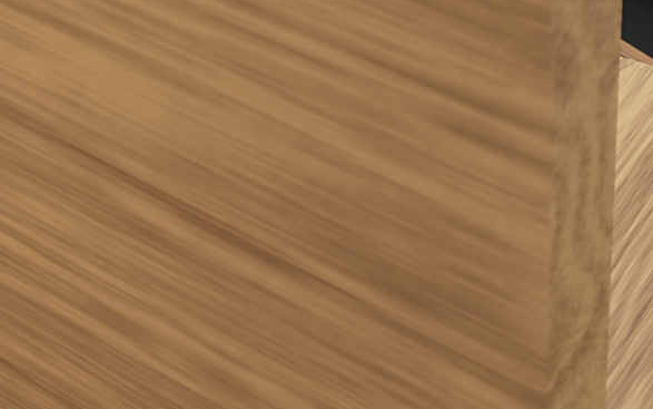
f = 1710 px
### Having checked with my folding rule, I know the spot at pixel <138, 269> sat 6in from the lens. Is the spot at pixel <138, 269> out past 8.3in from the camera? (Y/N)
N

